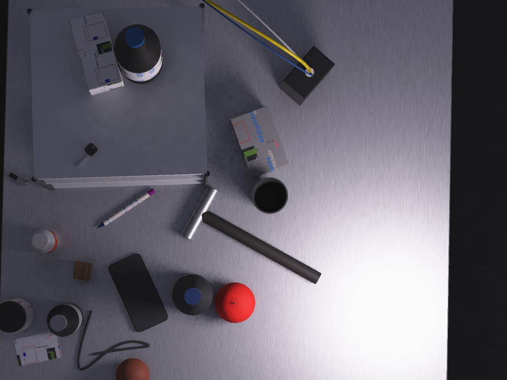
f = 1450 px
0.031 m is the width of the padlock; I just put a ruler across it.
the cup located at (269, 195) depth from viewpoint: 2.88 m
